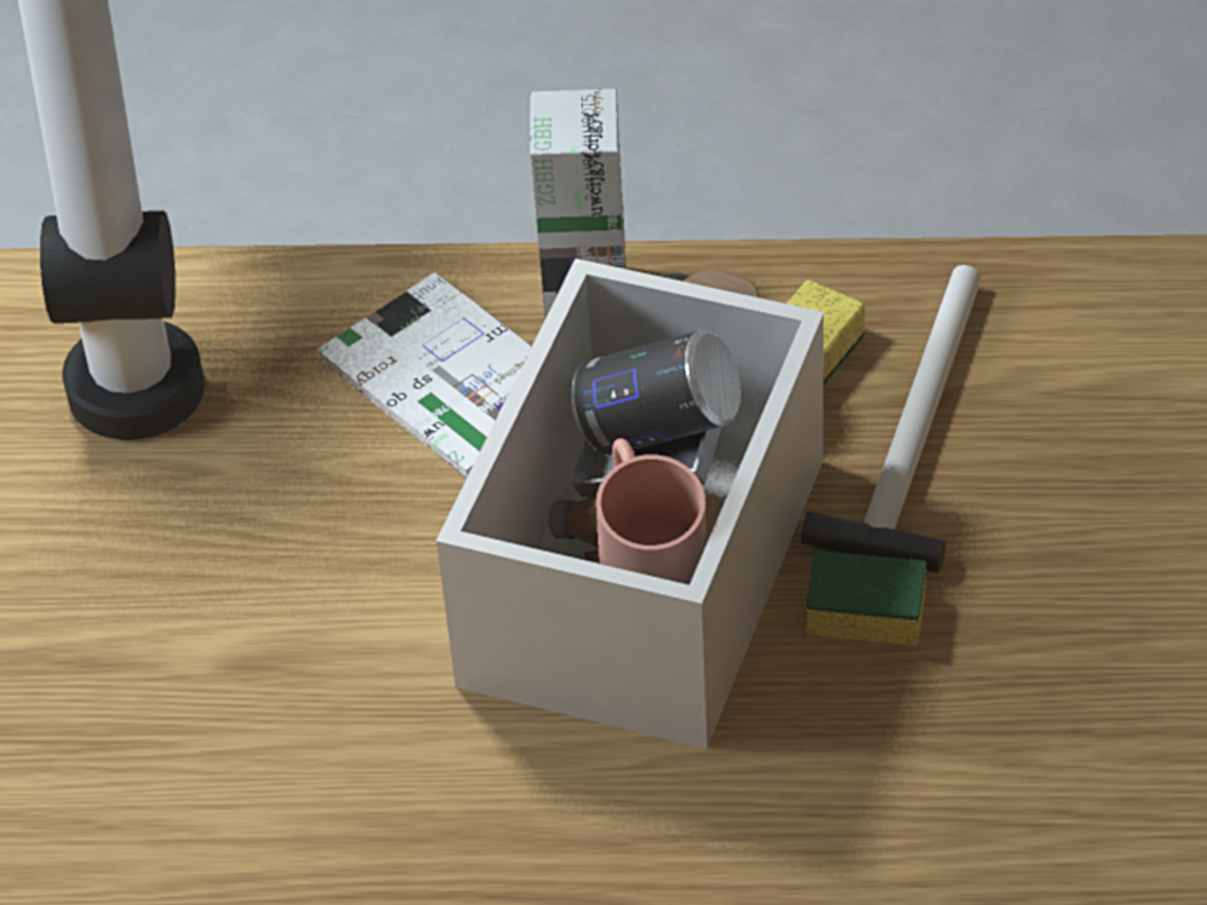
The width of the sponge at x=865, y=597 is 0.09 meters.
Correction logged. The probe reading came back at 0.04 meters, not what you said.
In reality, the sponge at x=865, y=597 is 0.04 meters wide.
